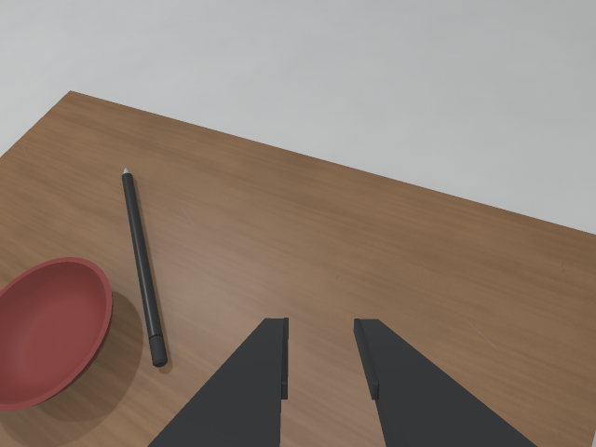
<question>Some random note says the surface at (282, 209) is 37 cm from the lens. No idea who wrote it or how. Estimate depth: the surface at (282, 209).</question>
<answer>The depth is 26 cm.</answer>
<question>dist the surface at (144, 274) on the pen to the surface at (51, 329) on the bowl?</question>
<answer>Estimated: 6 cm.</answer>
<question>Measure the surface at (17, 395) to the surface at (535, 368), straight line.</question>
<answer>I'd say 23 cm.</answer>
